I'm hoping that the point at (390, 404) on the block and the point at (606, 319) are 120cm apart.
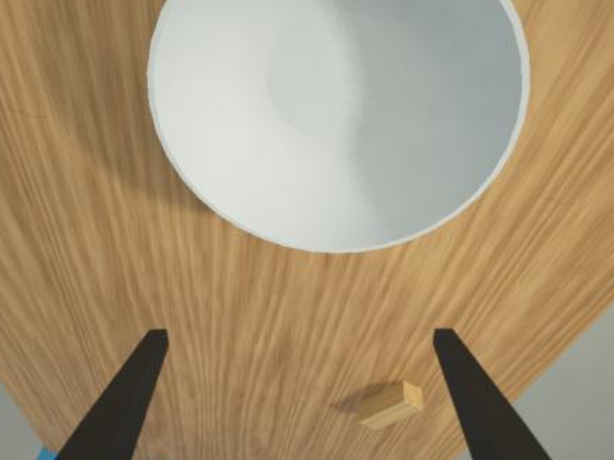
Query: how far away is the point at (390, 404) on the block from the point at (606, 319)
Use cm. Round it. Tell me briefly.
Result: Roughly 149cm in a straight line.
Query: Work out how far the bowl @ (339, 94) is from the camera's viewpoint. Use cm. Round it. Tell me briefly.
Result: Around 25cm.
